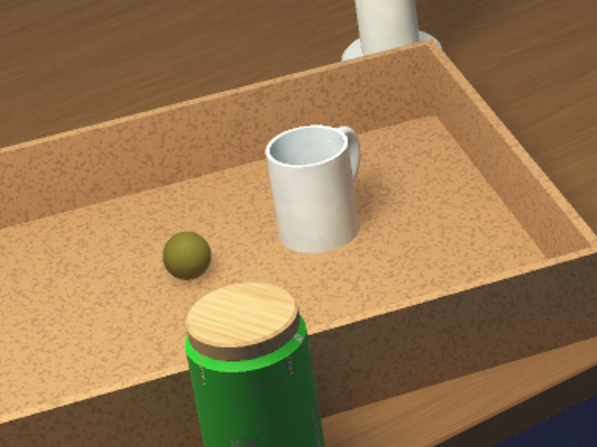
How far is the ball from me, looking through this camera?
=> Approximately 1.85 m
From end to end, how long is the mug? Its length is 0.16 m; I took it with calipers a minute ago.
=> 0.16 m
